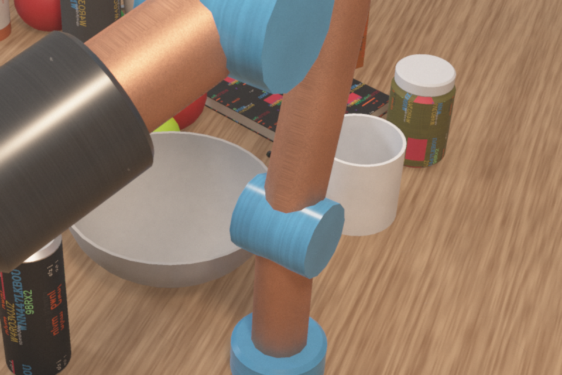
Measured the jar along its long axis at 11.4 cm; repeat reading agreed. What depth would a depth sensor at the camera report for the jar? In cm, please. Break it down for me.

True span ≈ 11.4 cm (from the question)
Edge pixels: (411, 167), (427, 55)
Span in the image = √((427 − 411)² + (167 − 55)²) = 113 px
Focal length ≈ 1150 px
Depth = focal length × true span / span in the image = 1150 × 11.4 / 113 = 116.0 cm
